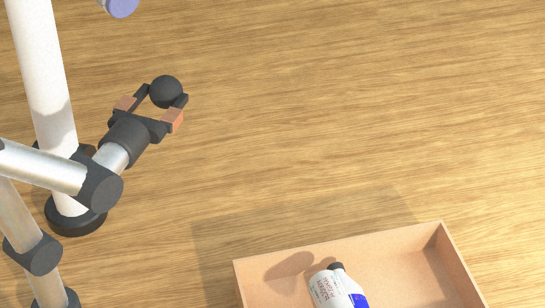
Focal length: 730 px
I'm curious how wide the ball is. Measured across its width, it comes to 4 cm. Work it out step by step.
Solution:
Real size ~ 4.0 cm (from the question)
So the width is 4.0 cm.
